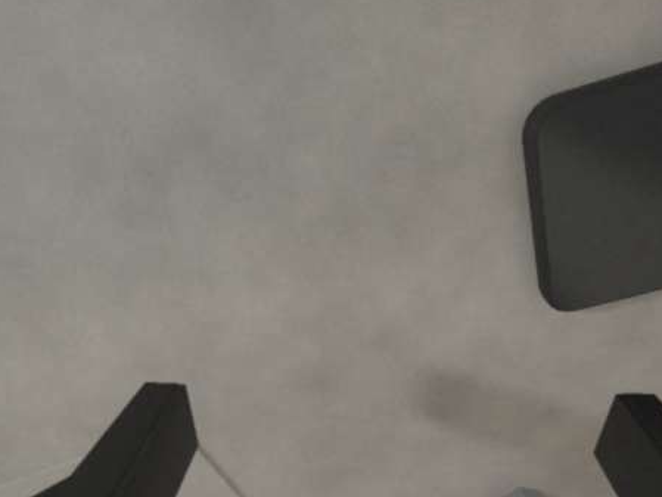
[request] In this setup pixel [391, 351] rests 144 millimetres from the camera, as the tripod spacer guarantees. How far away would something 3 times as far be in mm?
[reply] That would be 432 millimetres.
